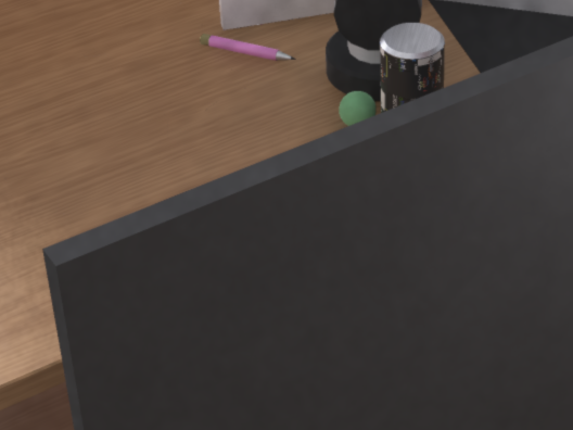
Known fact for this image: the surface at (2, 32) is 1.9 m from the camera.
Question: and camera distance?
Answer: 1.9 m.

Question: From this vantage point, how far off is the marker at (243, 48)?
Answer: 1.833 m.

